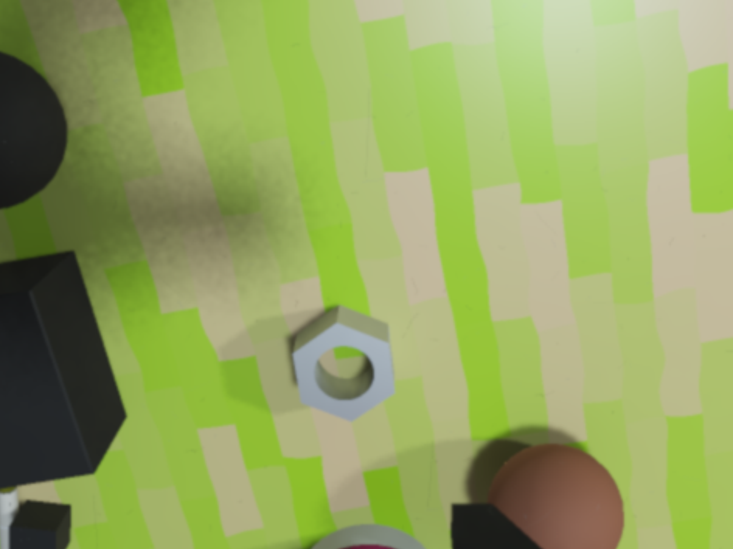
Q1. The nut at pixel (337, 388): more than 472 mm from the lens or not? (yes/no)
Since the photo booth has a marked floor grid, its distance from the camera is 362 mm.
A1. no

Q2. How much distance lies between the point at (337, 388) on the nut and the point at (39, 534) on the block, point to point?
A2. roughly 145 mm

